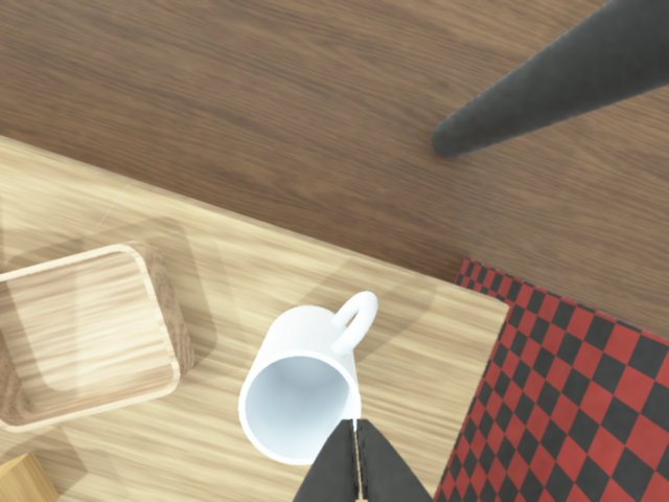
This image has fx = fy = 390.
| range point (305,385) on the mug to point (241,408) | 96 mm |
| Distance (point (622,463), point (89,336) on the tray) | 491 mm |
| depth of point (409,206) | 910 mm |
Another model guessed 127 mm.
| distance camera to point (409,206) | 910 mm |
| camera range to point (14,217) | 289 mm |
